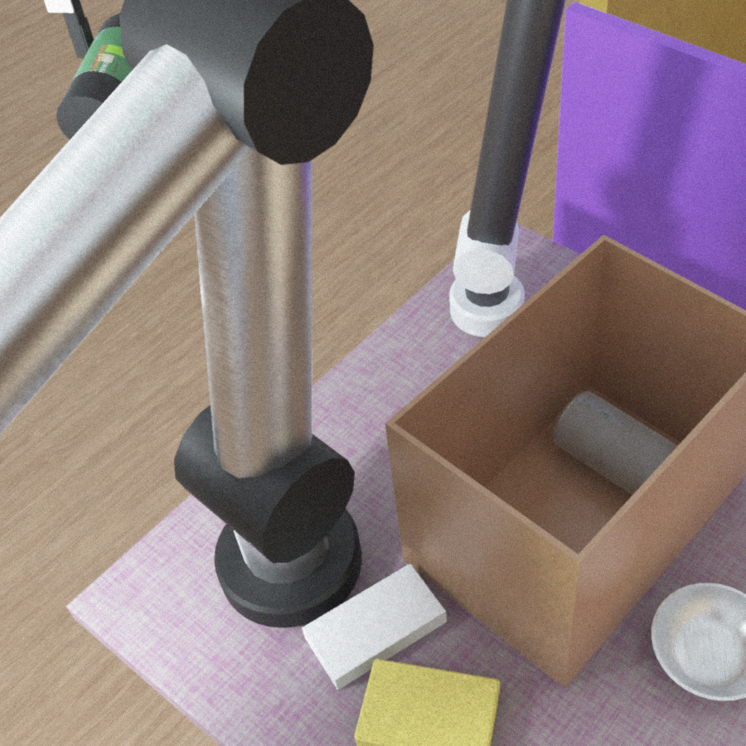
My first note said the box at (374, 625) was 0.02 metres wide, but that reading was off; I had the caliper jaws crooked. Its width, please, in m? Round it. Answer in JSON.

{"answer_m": 0.06}

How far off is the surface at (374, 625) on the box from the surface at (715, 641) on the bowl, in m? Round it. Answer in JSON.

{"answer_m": 0.31}

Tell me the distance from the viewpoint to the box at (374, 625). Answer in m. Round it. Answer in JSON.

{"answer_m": 0.94}

